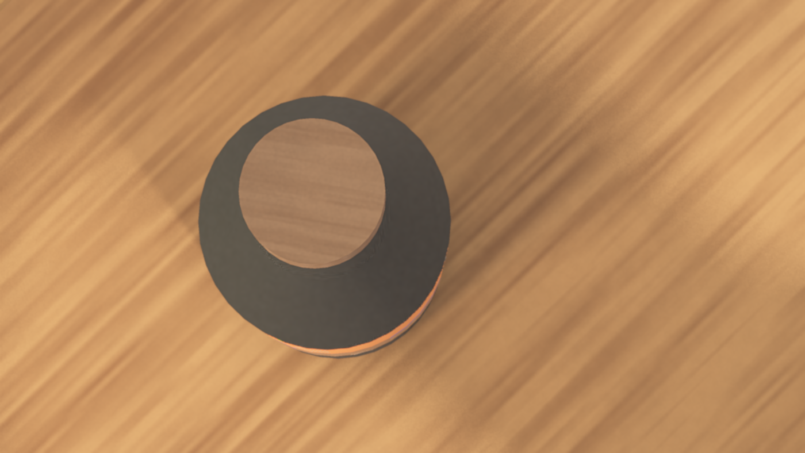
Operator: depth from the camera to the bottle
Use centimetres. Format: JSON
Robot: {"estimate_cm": 59}
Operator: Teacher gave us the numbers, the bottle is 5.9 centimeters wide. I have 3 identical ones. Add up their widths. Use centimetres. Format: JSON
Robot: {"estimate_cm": 17.7}
